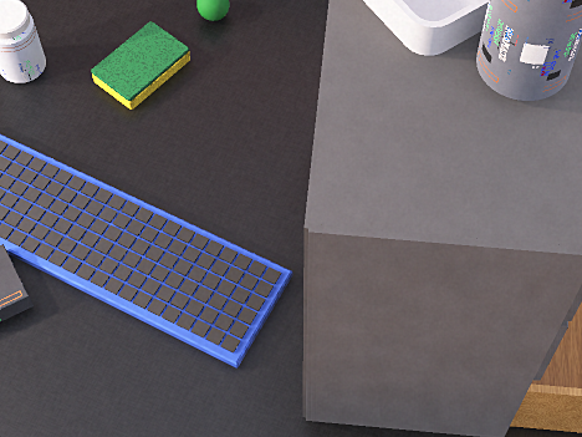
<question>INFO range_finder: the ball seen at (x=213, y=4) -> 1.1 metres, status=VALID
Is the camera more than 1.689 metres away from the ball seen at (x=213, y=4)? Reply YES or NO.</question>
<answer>NO</answer>
